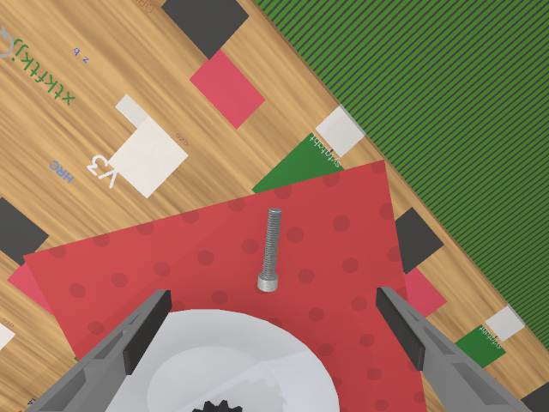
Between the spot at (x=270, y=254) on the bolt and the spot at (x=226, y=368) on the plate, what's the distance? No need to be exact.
9 centimetres
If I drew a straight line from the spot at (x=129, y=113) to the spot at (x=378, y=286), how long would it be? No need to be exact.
18 centimetres
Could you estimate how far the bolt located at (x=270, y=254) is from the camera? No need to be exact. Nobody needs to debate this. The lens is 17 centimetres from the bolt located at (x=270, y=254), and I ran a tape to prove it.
17 centimetres
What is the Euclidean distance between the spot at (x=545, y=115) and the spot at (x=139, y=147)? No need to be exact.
101 centimetres
